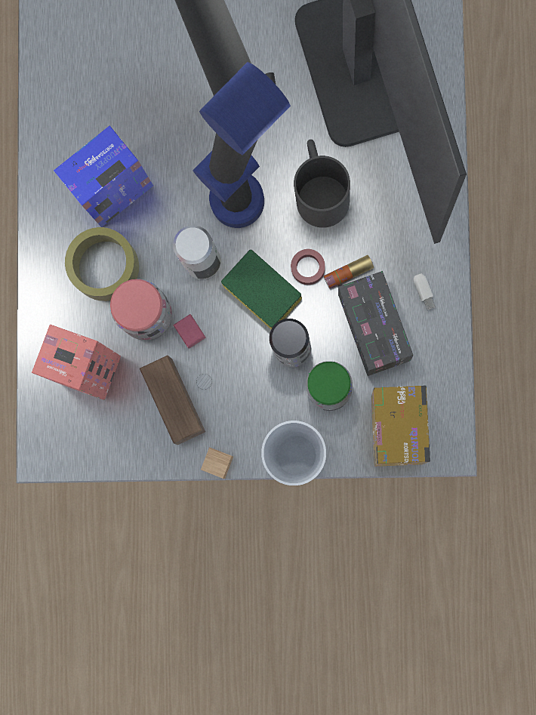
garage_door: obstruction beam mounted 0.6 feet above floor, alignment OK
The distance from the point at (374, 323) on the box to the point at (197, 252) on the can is 0.8 feet.
